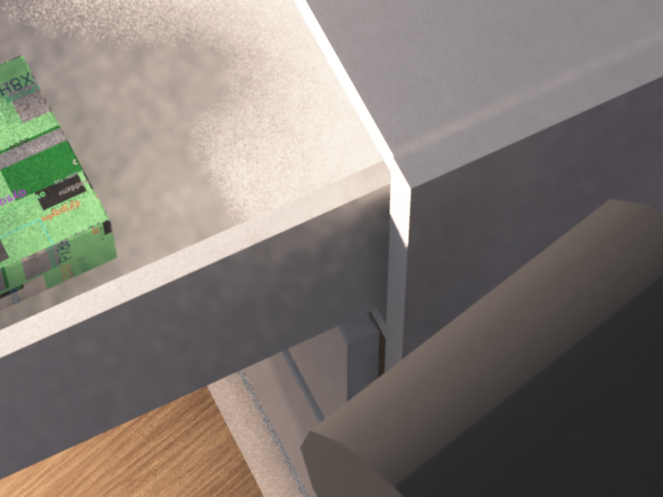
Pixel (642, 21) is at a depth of 83.3 centimetres.
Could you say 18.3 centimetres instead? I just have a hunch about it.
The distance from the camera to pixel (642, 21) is 83.3 centimetres.
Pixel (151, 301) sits 84.1 centimetres from the camera.
